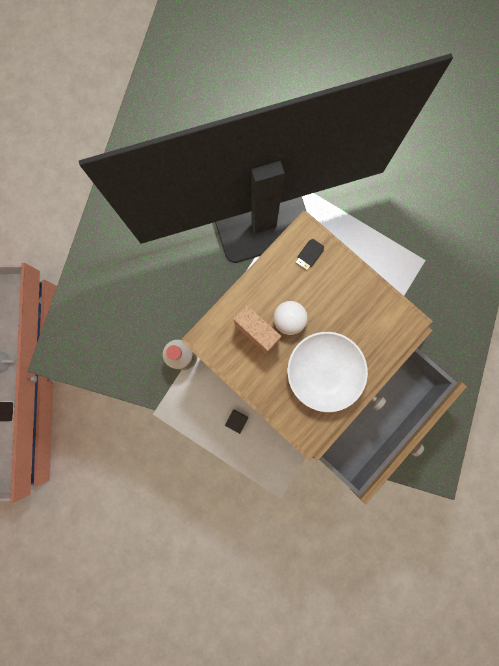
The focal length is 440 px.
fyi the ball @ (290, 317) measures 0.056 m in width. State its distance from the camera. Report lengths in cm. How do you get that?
True span ≈ 5.6 cm (as stated)
Edges: (273, 318), (307, 318)
Span in the image = 307 − 273 = 34 px
Depth = focal length × true span ÷ span in the image = 440 × 5.6 ÷ 34 = 72.5 cm
